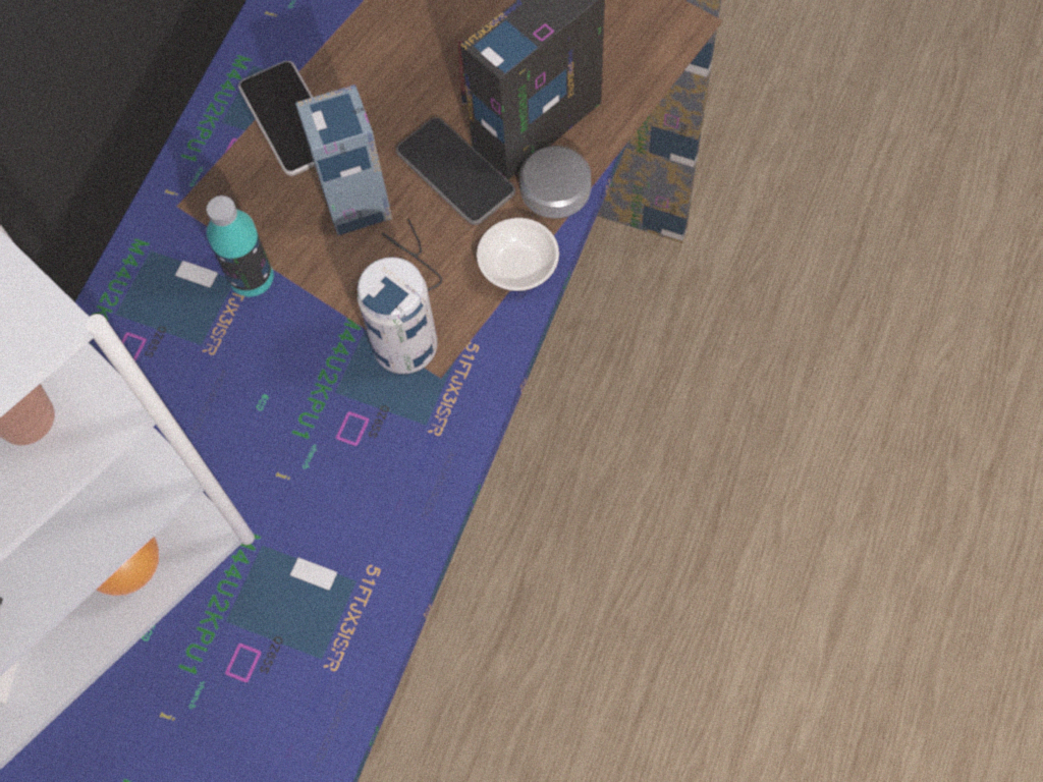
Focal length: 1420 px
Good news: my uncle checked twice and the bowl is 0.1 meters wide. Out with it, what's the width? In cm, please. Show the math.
True size = 10.0 cm (as stated)
Answer: 10.0 cm
